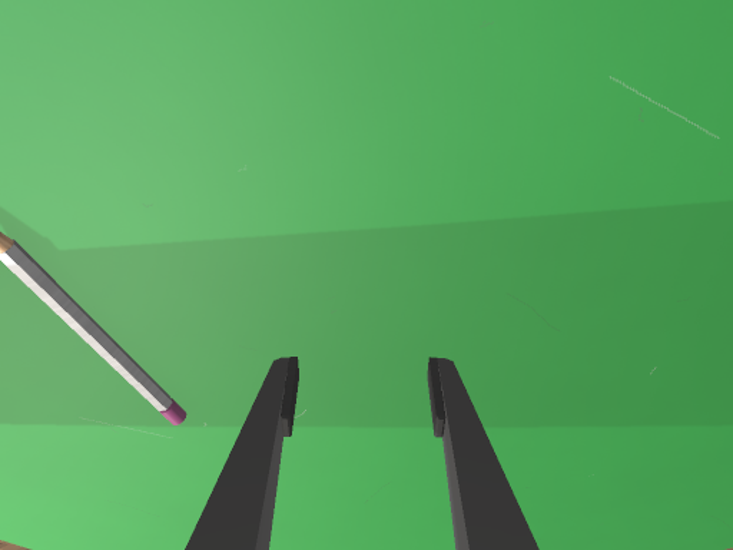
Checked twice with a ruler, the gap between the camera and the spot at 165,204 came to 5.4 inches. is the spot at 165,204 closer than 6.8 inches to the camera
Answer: Yes
